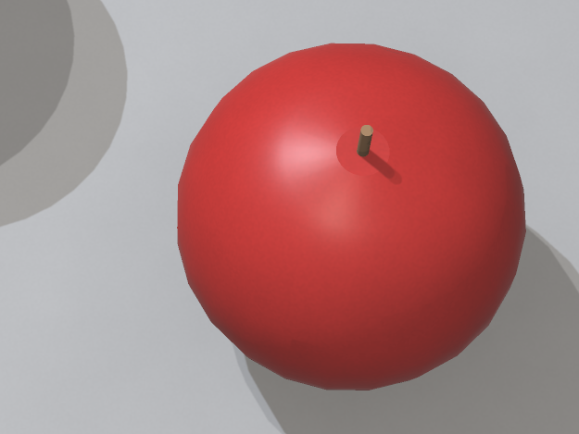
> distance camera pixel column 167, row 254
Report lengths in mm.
Roughly 492 millimeters from the viewpoint.
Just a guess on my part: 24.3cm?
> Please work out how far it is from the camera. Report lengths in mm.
Somewhere near 492 millimeters.
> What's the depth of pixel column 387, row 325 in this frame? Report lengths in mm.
That's 430 millimeters.
